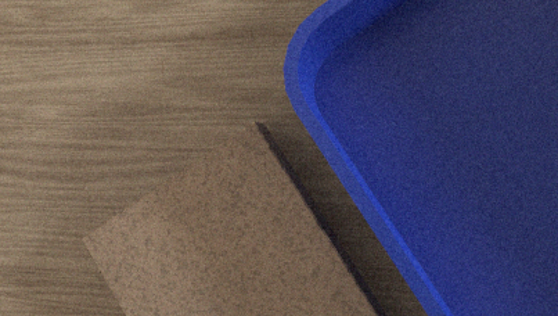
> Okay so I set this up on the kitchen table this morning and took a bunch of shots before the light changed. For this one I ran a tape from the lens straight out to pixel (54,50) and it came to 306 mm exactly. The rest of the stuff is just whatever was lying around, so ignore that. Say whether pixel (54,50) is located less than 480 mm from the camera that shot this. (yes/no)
Yes.
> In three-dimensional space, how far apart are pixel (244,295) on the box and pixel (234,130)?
About 81 mm.
